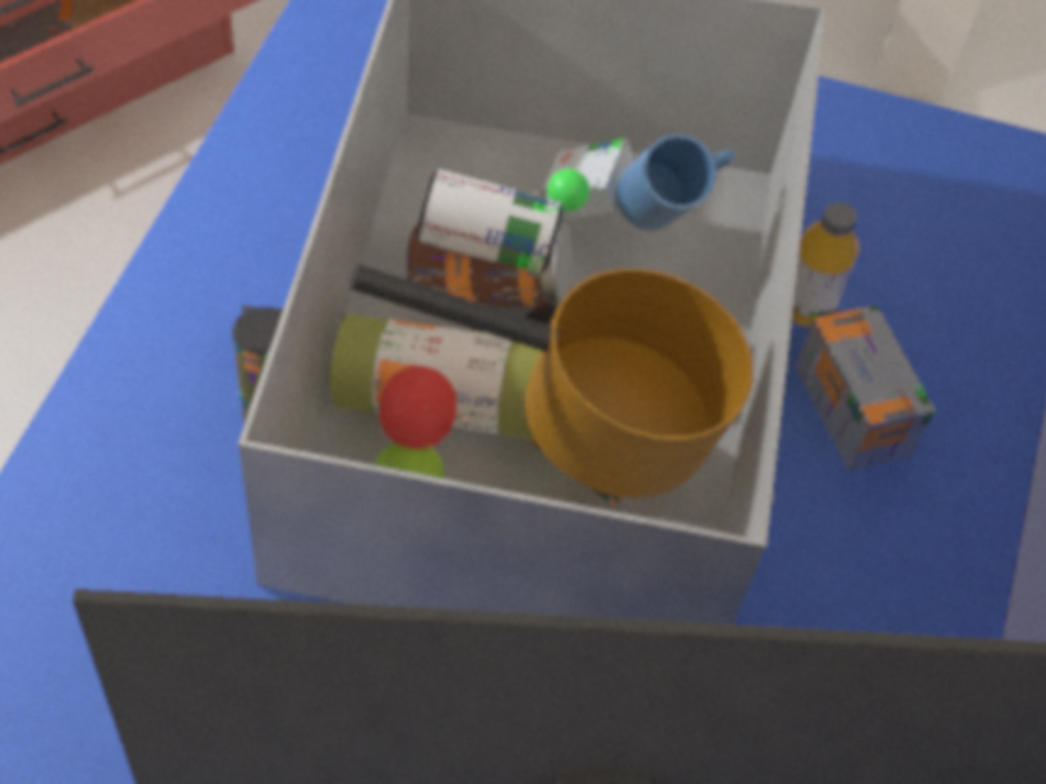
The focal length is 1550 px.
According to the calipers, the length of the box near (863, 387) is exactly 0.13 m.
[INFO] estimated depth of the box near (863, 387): 1.24 m.
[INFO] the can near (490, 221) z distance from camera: 1.22 m.
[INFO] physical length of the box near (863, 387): 0.13 m.
